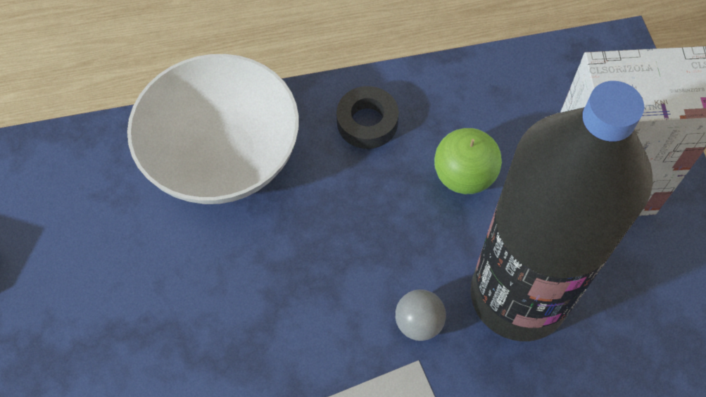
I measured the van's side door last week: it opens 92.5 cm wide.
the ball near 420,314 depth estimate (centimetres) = 68.3
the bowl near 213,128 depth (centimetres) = 80.6
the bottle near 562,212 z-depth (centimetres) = 50.2
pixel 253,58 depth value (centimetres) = 166
